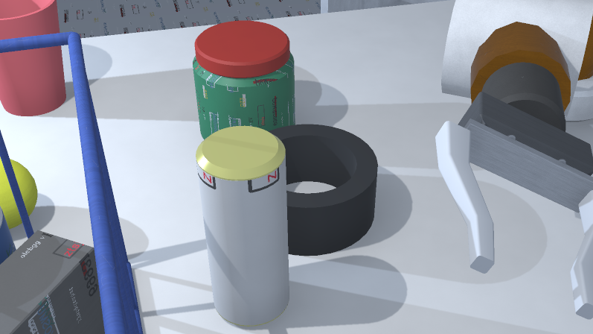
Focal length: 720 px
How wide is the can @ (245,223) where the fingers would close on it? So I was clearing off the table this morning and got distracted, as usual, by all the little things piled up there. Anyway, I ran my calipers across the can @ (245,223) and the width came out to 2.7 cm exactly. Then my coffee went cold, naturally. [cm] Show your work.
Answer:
Physical span = 2.7 cm (your figure)
Answer: 2.7 cm
